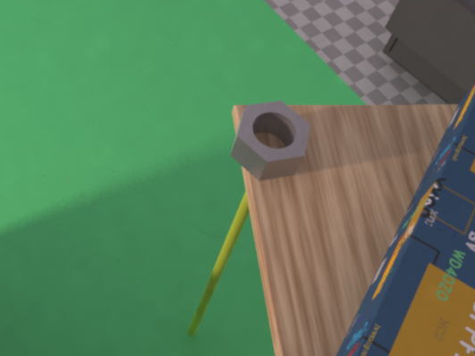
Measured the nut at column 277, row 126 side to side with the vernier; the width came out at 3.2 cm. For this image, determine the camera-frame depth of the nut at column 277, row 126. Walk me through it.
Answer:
Actual size = 3.2 cm (given)
Opposite edges: (237, 131), (305, 150)
Size in pixels = sqrt((305 - 237)**2 + (150 - 131)**2) = 71 px
Focal length ~ 720 px
Distance = focal length * actual size / size in pixels = 720 * 3.2 / 71 = 32.5 cm
